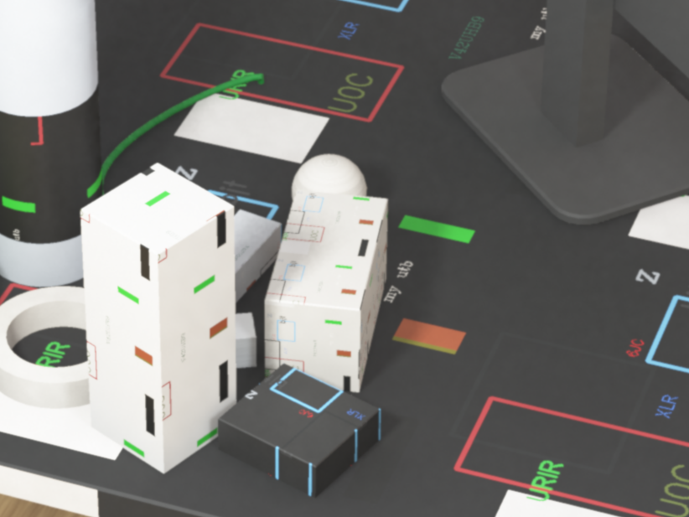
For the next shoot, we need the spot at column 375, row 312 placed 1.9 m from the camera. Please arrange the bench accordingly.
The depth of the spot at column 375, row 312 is 2.31 m.
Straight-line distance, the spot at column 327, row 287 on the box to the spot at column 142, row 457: 0.18 m.
